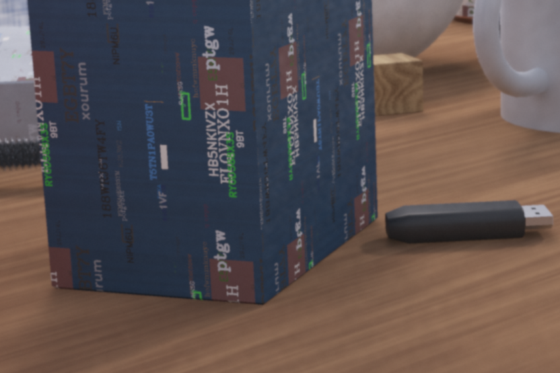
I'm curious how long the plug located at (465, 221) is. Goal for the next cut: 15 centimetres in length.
The true length of the plug located at (465, 221), not its pixel size, is 5.1 centimetres.
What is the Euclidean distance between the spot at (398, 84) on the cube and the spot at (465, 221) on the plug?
Taking depth into account, the spot at (398, 84) on the cube and the spot at (465, 221) on the plug are 20.8 centimetres apart.
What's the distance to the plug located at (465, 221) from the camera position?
The plug located at (465, 221) sits 49.7 centimetres from the camera.
